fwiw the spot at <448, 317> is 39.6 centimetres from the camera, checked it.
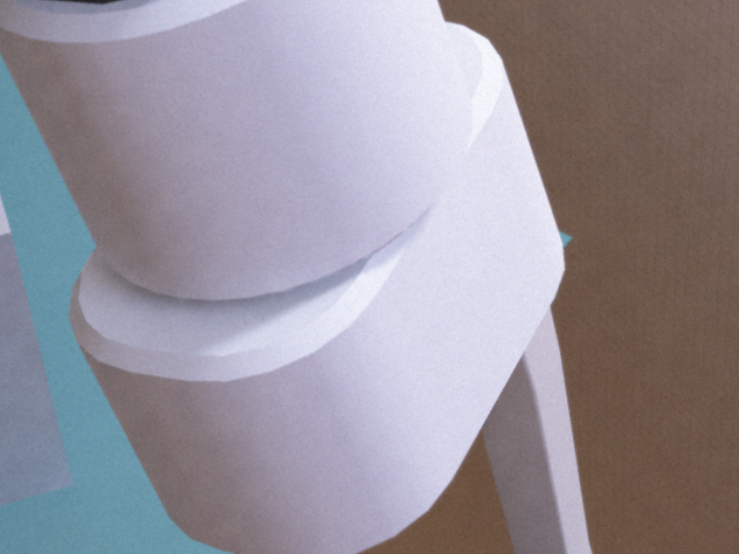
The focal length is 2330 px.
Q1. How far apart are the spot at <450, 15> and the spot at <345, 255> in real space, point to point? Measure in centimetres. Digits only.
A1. 86.8

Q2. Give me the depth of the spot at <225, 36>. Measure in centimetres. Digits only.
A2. 34.2

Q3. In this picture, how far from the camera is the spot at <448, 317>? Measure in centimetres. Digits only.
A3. 39.6

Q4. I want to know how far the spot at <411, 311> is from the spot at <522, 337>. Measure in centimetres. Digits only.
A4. 4.1

